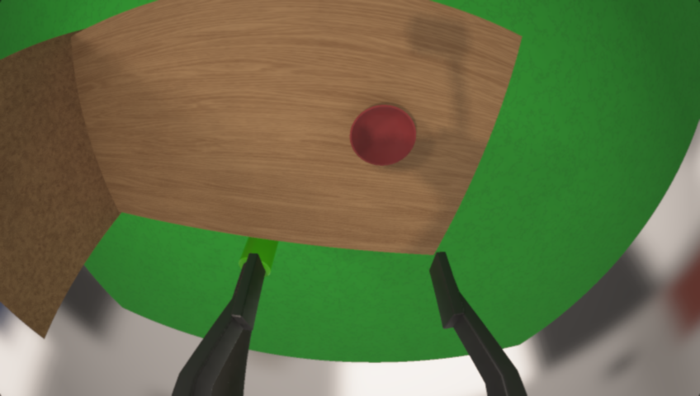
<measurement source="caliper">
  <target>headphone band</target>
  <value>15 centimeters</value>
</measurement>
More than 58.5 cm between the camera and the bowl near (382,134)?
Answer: No
